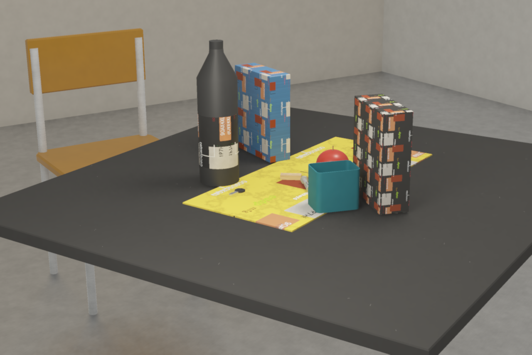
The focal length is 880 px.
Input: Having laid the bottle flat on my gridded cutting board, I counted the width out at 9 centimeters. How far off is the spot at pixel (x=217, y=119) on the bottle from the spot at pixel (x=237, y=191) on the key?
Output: 17 centimeters.
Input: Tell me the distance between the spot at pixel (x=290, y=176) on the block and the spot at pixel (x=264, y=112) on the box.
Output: 20 centimeters.
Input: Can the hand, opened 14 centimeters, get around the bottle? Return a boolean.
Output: True
